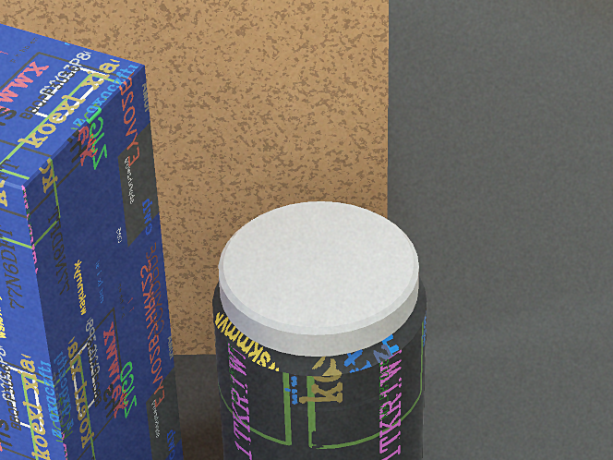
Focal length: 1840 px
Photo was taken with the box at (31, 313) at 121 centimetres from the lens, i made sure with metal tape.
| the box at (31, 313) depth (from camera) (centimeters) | 121 |
